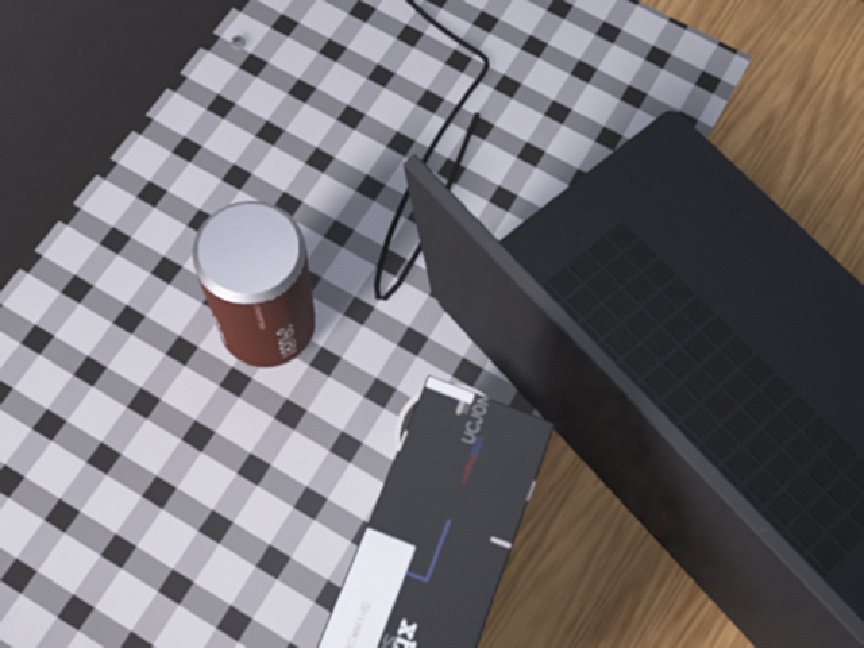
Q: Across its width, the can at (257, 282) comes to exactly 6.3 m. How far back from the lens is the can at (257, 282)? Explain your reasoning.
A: 6.3 m can't be right, so I'll go by the picture.
Real size ~ 6.3 cm
Opposite edges: (207, 301), (308, 267)
Size in pixels = sqrt((308 - 207)**2 + (301 - 267)**2) = 107 px
Focal length ~ 1050 px
Depth = focal length * real size / size in pixels = 1050 * 6.3 / 107 = 61.8 cm
